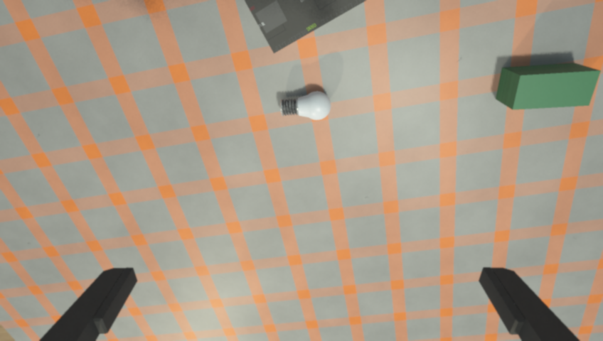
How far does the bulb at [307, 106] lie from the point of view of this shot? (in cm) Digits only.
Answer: 26.3
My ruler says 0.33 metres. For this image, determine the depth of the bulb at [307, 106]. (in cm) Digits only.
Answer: 33
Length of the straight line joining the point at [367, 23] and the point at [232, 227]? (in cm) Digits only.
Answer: 28.6
